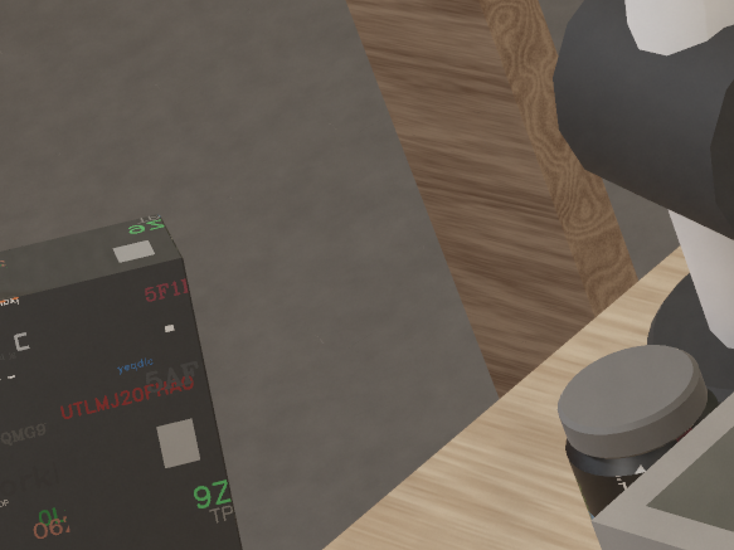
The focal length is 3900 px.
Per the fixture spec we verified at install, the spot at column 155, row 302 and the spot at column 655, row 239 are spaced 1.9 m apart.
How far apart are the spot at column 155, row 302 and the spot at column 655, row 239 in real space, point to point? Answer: 1.9 m
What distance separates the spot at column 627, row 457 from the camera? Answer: approx. 1.2 m
